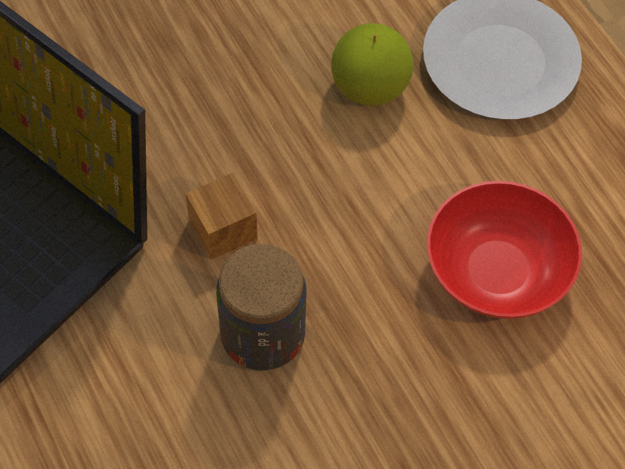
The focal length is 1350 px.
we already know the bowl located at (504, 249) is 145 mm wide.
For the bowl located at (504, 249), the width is 145 mm.
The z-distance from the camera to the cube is 1267 mm.
